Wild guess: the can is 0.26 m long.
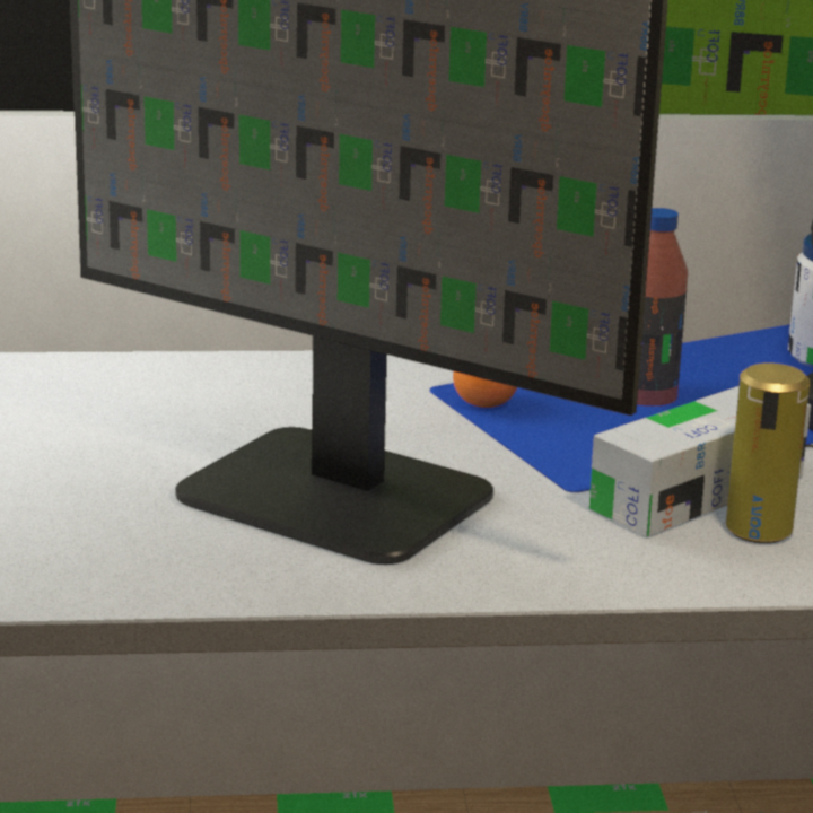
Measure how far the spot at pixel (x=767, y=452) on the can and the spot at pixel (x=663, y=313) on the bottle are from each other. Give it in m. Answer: Approx. 0.28 m.
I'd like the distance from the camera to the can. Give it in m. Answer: Approx. 1.53 m.
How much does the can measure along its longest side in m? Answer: Approx. 0.14 m.
